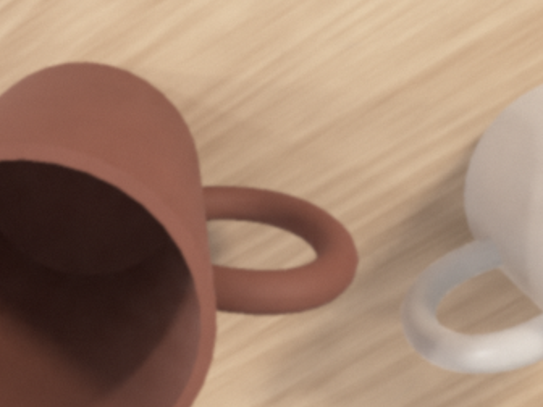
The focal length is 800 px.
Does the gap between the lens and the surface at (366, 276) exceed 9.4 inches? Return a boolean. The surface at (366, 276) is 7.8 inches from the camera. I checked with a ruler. False.
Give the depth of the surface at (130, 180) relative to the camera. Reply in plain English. The z-distance from the camera to the surface at (130, 180) is 4 inches.
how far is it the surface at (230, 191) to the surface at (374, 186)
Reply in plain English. Going straight from the surface at (230, 191) to the surface at (374, 186) covers 1.6 inches.
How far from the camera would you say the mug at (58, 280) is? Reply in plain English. The mug at (58, 280) is at a depth of 7.1 inches.
